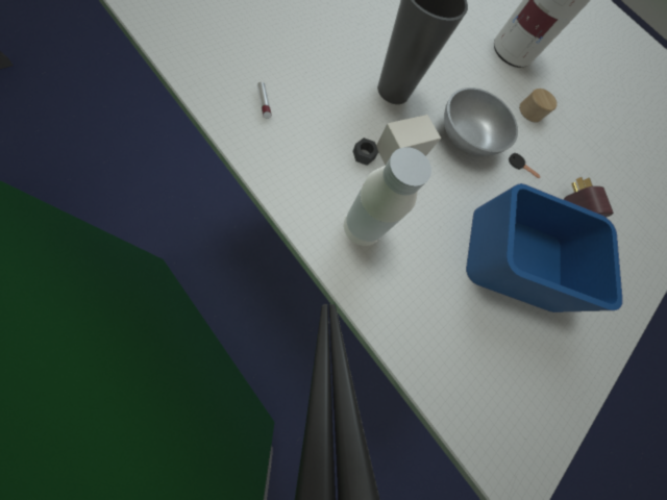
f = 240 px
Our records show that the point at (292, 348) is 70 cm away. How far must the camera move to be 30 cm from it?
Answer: 40 cm
